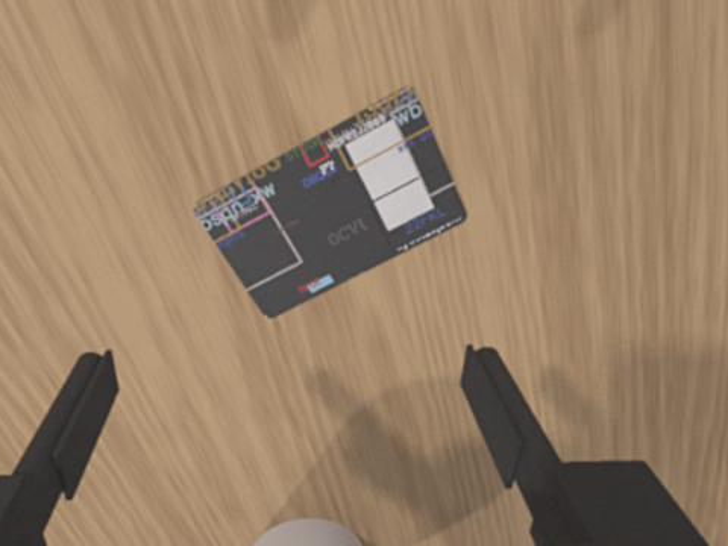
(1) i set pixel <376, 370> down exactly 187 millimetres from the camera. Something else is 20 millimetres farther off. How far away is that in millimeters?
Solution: 207 millimetres
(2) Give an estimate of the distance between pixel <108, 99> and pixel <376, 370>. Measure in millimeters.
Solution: 118 millimetres
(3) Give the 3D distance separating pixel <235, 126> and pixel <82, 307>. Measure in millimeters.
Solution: 74 millimetres
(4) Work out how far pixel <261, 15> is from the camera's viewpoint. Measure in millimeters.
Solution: 134 millimetres
